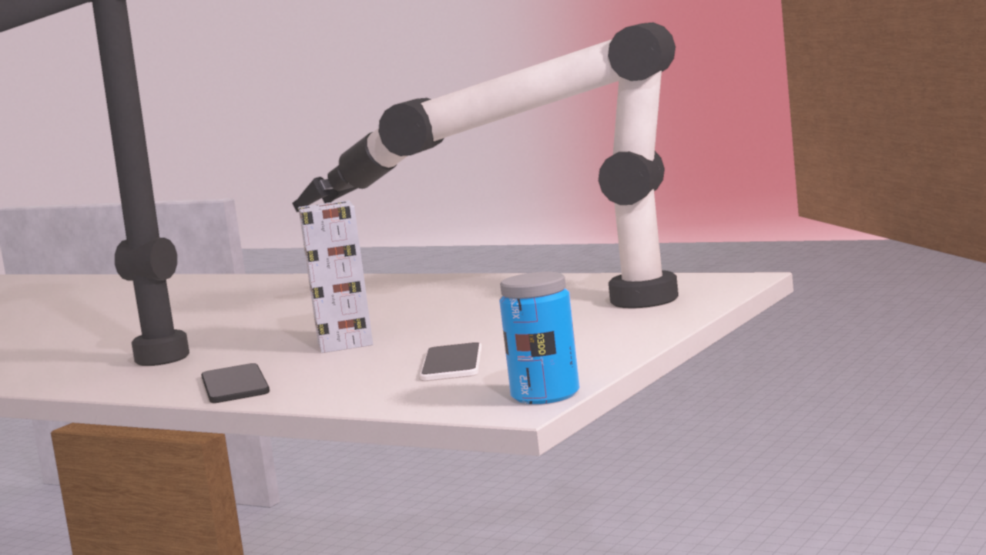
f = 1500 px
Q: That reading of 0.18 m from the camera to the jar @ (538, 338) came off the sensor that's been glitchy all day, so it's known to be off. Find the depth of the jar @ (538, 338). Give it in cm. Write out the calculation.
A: Actual size ≈ 7.7 cm
Endpoints: (503, 342), (573, 334)
Size in pixels = sqrt((573 - 503)^2 + (342 - 334)^2) = 70 px
Distance = focal length * actual size / size in pixels = 1500 * 7.7 / 70 = 165.0 cm
